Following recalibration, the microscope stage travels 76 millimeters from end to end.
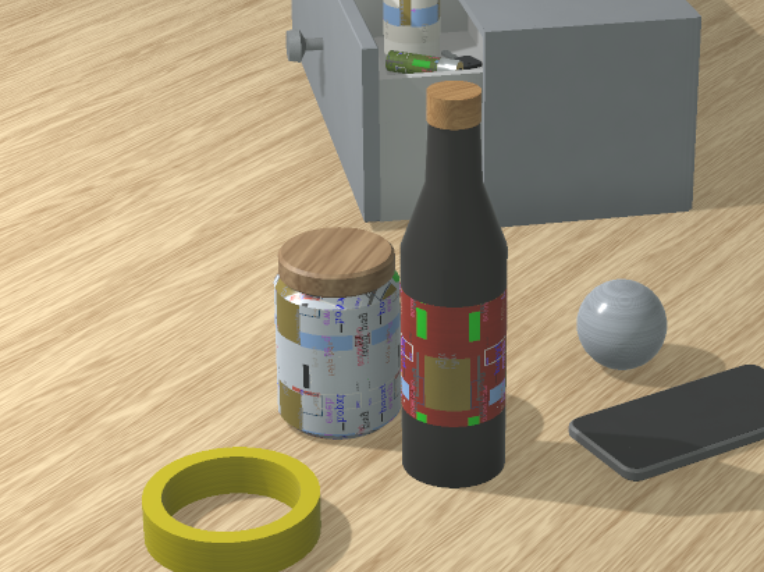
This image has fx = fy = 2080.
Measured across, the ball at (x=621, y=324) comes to 54 millimeters.
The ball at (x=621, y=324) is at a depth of 1279 millimeters.
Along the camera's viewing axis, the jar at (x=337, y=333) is 1199 millimeters out.
